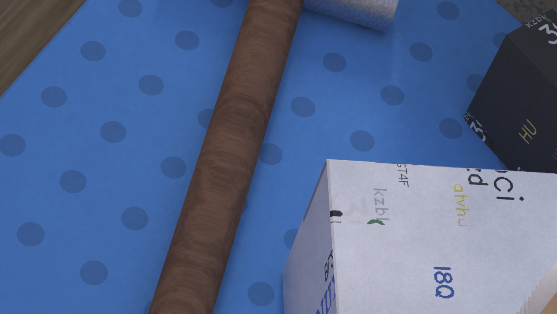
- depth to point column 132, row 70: 635 millimeters
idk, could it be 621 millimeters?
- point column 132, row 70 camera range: 635 millimeters
